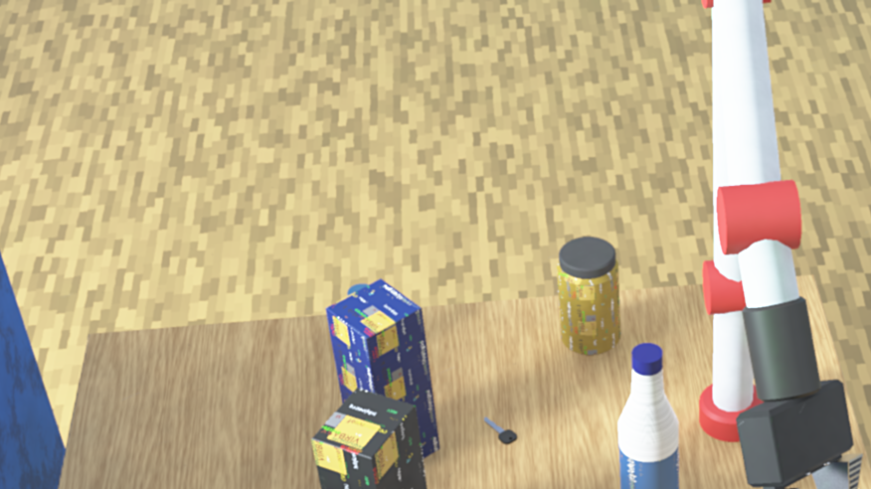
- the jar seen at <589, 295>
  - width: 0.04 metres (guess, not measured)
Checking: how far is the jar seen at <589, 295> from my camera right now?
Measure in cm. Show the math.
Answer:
Physical size ≈ 6.8 cm
Opposite edges: (559, 297), (619, 293)
Size in the image = √((619 - 559)² + (297 - 293)²) = 60 px
Focal length ≈ 1750 px
Depth = focal length × physical size / size in the image = 1750 × 6.8 / 60 = 198.3 cm
